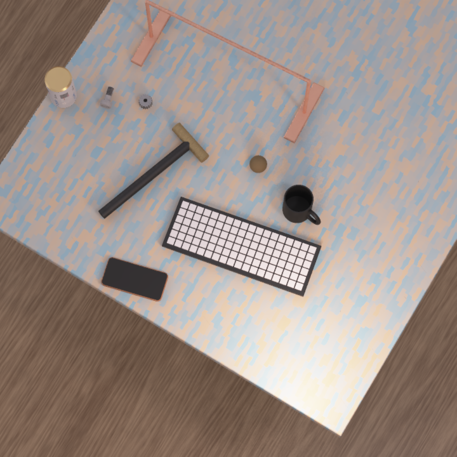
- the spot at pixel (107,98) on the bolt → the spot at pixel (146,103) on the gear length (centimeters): 10
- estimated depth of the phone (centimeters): 338
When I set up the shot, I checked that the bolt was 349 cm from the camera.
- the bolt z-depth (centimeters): 349
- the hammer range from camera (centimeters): 343
